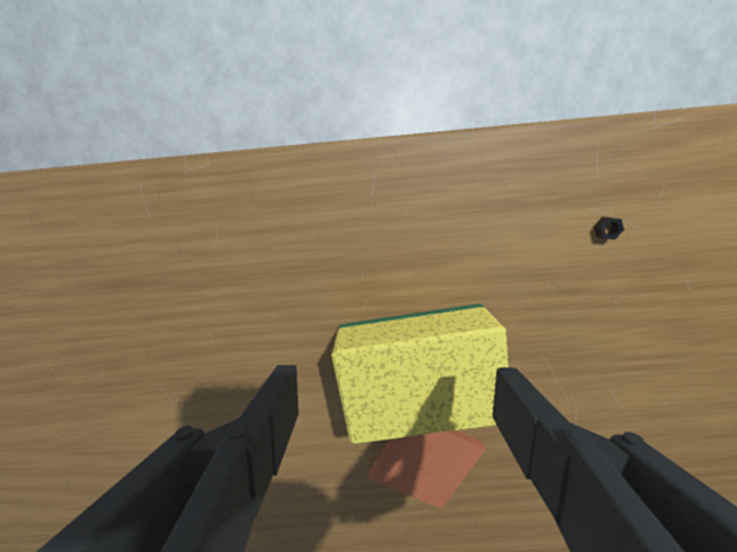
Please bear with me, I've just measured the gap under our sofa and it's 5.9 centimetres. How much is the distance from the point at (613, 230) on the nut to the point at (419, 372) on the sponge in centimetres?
14.8 centimetres
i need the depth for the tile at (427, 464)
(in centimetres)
23.8 centimetres
